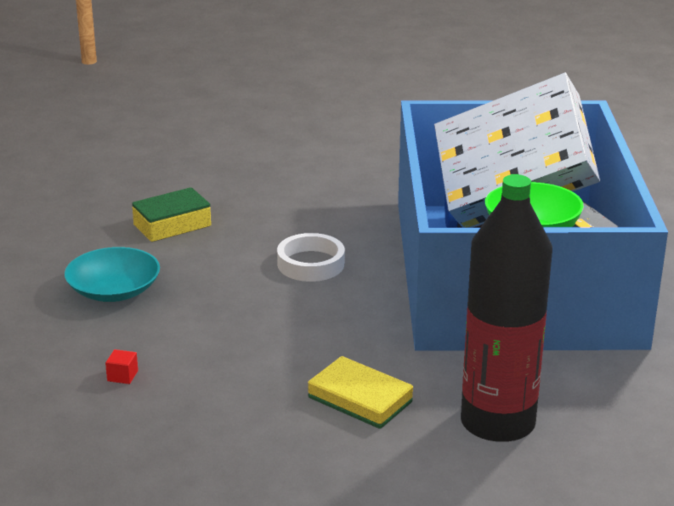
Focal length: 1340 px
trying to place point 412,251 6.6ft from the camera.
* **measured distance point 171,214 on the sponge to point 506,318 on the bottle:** 2.1ft
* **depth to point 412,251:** 5.7ft
